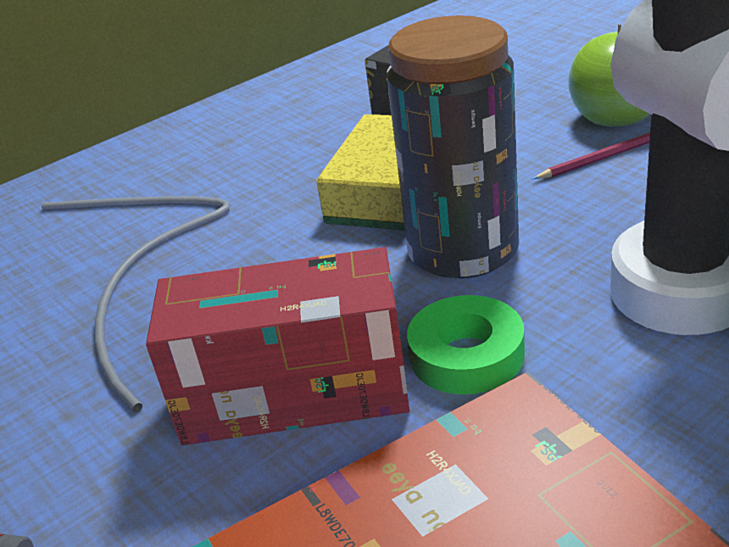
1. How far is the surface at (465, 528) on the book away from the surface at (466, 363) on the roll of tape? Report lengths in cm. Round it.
11 centimeters
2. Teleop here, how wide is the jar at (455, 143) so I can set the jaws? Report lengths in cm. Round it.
7 centimeters
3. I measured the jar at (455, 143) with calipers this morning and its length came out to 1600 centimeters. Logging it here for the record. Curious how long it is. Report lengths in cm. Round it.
About 16 centimeters, going by the photo. Is 1600 centimeters a typo?
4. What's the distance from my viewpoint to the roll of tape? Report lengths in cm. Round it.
52 centimeters
